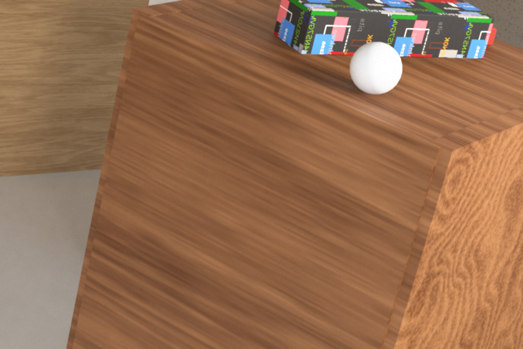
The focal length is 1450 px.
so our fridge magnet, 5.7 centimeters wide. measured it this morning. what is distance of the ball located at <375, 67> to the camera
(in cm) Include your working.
Physical size ≈ 3.8 cm
Opposite edges: (350, 68), (401, 68)
Size in pixels = 401 - 350 = 51 px
Distance = focal length · physical size / size in pixels = 1450 · 3.8 / 51 = 108.0 cm
